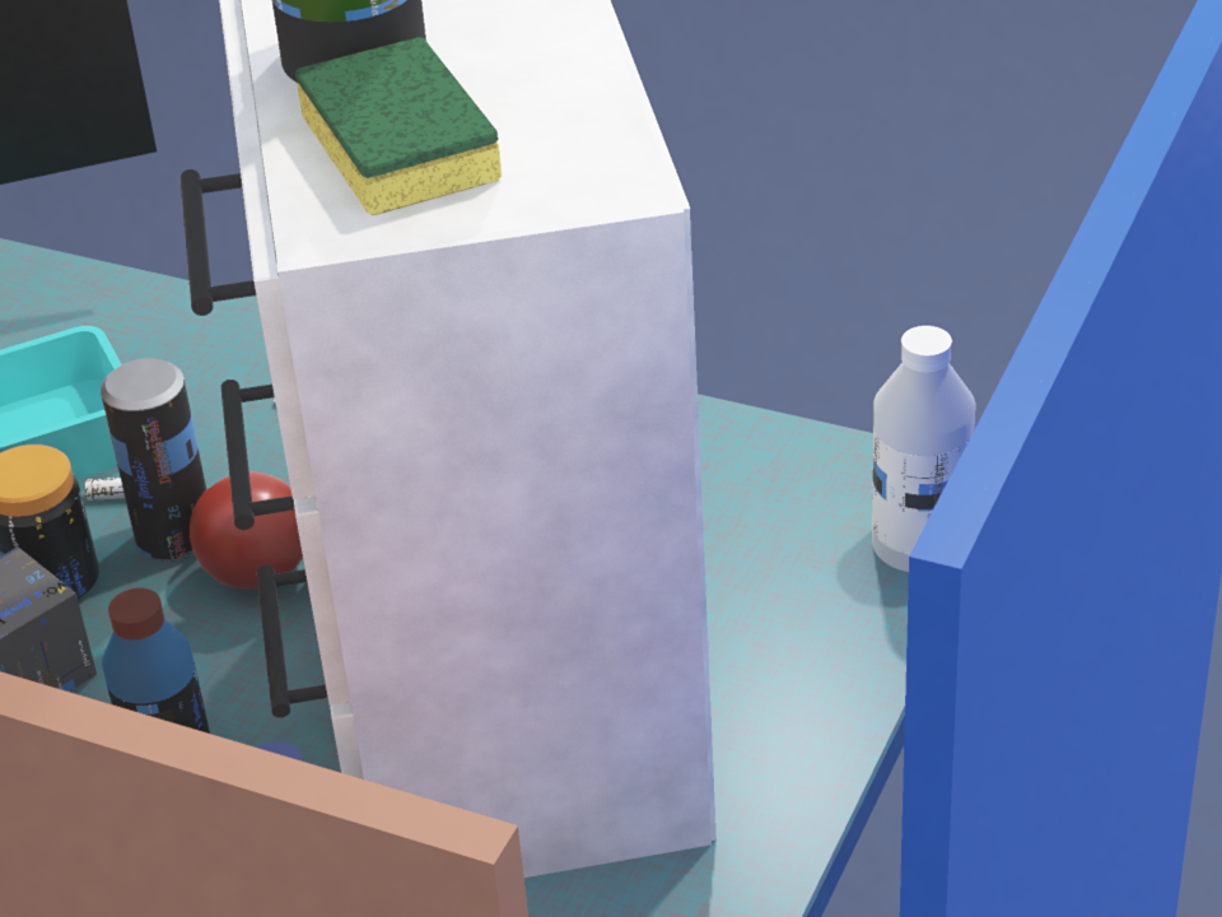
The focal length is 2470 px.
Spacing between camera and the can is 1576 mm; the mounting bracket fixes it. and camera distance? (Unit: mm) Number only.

1576

